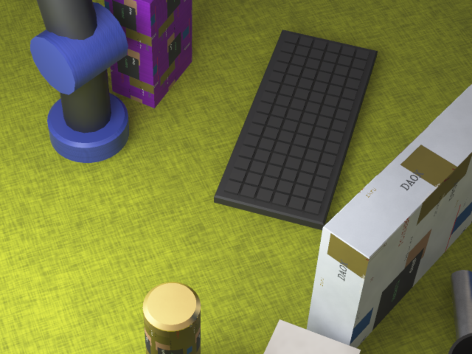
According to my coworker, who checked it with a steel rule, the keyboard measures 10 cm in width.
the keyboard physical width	10 cm.
